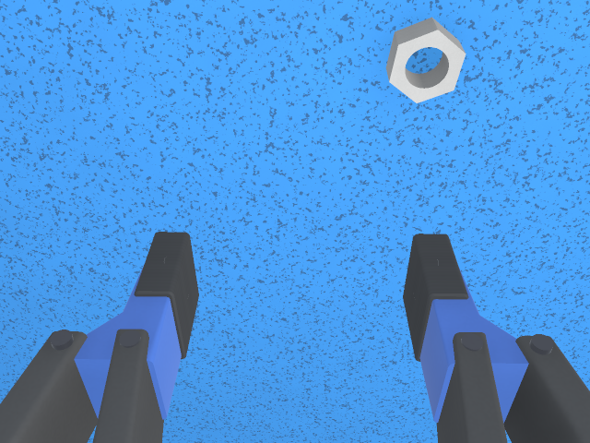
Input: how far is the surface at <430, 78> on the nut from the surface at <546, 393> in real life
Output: ~24.5 cm
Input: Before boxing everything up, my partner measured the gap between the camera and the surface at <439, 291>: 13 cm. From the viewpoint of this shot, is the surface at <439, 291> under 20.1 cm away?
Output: yes
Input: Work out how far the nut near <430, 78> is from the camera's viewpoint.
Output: That's 32 cm.
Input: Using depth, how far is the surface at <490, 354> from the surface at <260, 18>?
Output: 25.1 cm
